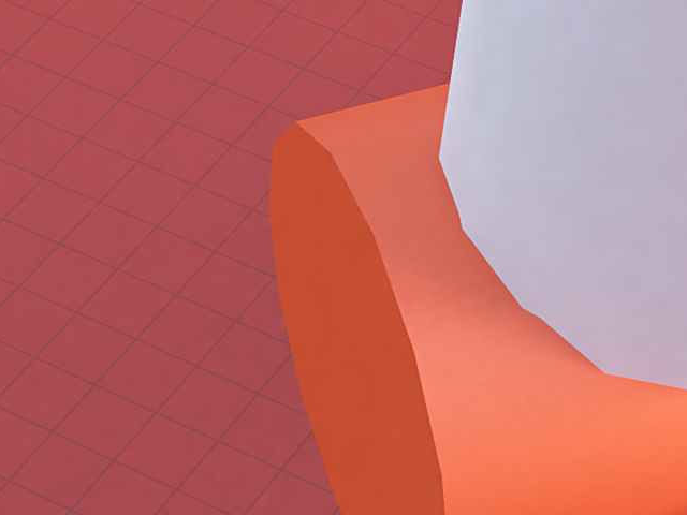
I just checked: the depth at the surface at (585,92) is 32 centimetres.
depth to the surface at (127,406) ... 59 centimetres
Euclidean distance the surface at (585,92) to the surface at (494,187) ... 3 centimetres
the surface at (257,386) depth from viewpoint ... 59 centimetres
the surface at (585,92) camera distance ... 32 centimetres
